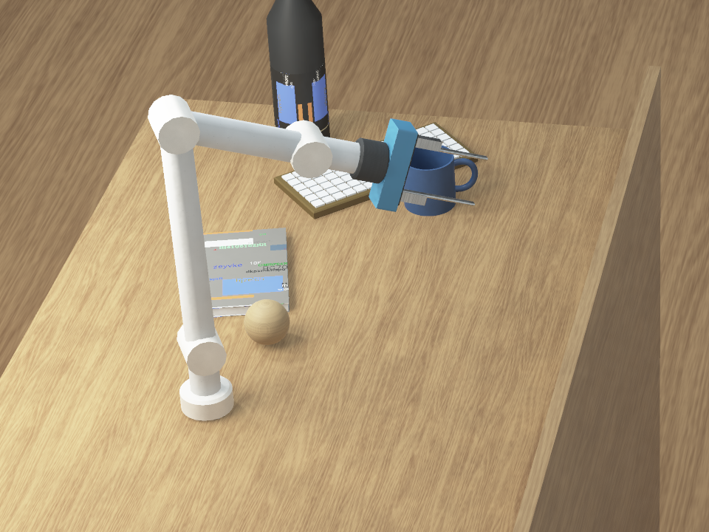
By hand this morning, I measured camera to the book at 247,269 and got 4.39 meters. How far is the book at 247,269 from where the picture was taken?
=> 4.39 meters
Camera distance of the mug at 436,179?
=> 4.48 meters
